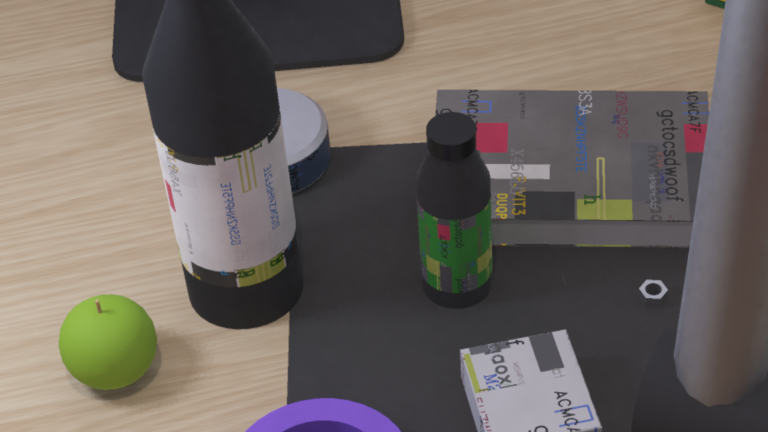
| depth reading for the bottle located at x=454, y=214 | 1043 mm |
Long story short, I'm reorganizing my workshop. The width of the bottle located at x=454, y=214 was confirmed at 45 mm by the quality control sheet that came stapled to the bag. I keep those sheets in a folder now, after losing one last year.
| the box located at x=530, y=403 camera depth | 1014 mm |
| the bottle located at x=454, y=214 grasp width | 45 mm |
